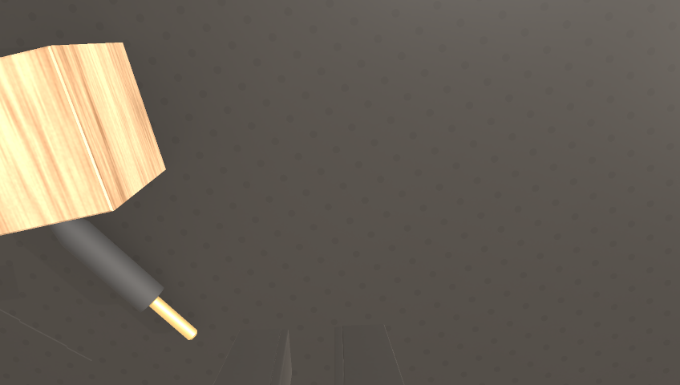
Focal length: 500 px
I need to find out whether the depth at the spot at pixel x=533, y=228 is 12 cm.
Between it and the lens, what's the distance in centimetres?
15.6 cm
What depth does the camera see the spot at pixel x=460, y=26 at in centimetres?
13.7 cm
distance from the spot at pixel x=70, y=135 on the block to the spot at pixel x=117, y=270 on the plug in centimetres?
5.5 cm
